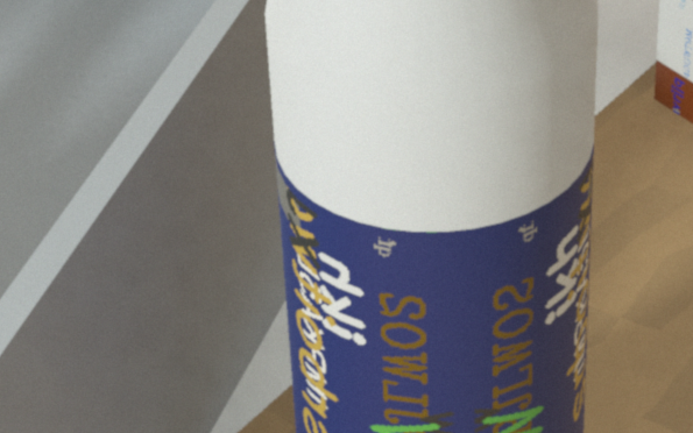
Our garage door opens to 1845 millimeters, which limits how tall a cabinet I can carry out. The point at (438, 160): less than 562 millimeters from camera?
yes
